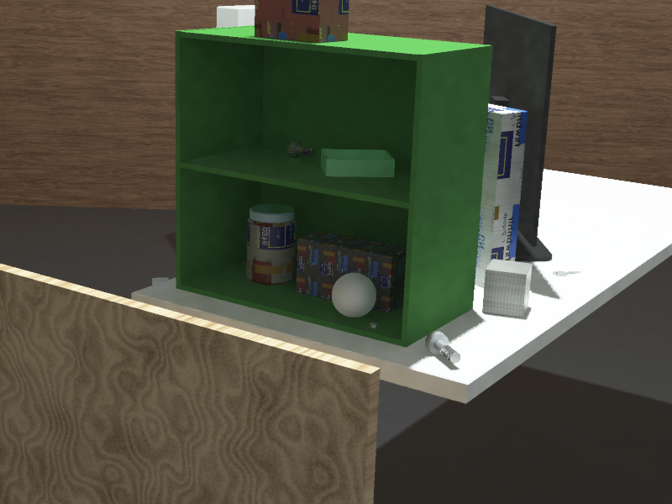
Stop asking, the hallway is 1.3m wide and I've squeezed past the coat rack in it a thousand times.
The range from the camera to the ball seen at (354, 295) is 1.6m.
